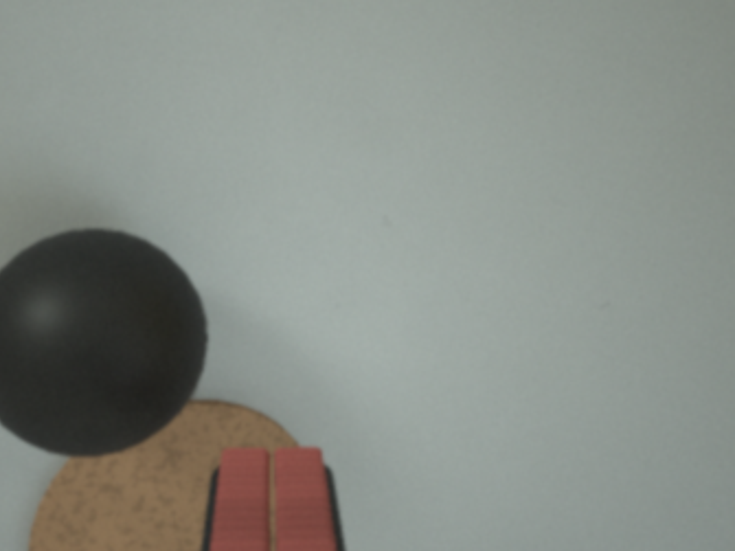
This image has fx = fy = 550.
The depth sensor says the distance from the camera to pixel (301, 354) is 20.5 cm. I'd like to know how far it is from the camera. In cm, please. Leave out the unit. 20.5
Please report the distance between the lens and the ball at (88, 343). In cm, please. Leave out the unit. 11.2
